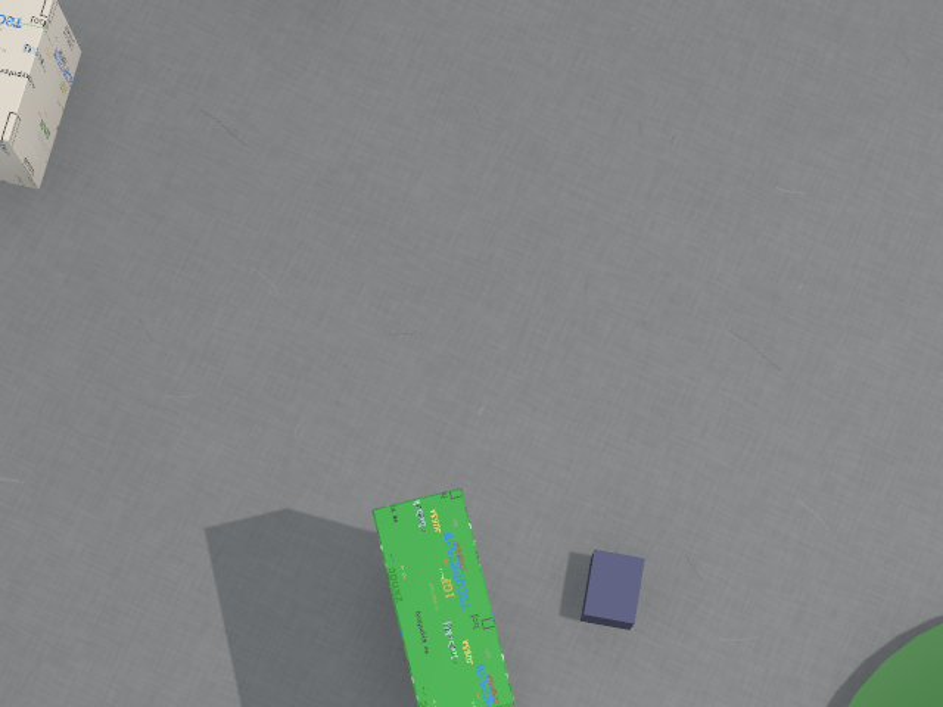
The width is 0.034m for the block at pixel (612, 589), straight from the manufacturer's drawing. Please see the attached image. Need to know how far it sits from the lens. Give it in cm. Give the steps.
True size ≈ 3.4 cm (your figure)
Opposite edges: (586, 585), (638, 594)
Size in pixels = √((638 - 586)² + (594 - 585)²) = 53 px
Focal length ≈ 1770 px
Depth = focal length · true size / size in pixels = 1770 · 3.4 / 53 = 113.5 cm
